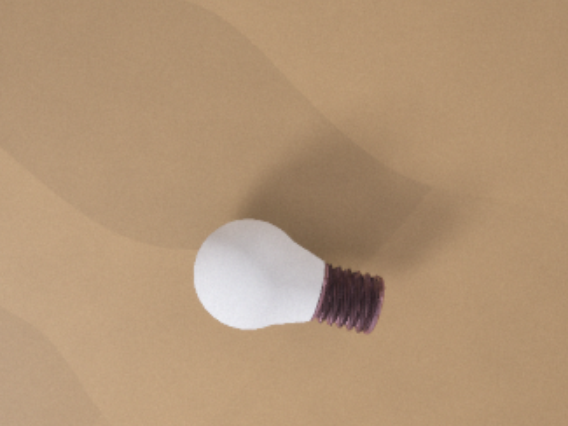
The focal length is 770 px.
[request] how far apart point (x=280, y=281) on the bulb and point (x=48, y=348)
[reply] around 81 mm
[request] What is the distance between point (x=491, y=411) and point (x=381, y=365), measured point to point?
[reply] around 38 mm
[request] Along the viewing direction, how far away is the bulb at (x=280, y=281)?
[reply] around 195 mm
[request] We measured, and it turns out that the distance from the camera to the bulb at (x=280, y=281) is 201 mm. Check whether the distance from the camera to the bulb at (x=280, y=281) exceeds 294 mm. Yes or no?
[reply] no
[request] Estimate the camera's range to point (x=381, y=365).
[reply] around 239 mm
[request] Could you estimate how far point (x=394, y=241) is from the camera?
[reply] around 228 mm
